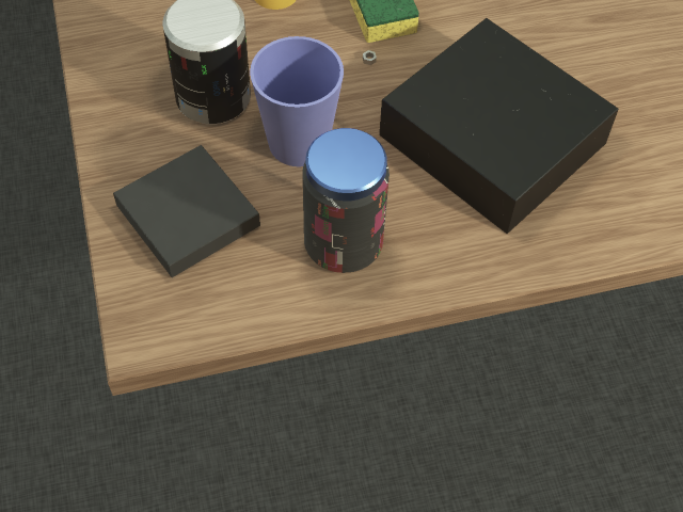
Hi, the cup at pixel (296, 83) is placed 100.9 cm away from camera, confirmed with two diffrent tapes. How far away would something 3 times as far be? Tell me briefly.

Going by the figure you gave, it's 302.7 cm.

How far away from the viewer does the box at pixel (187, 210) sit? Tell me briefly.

96.4 cm.

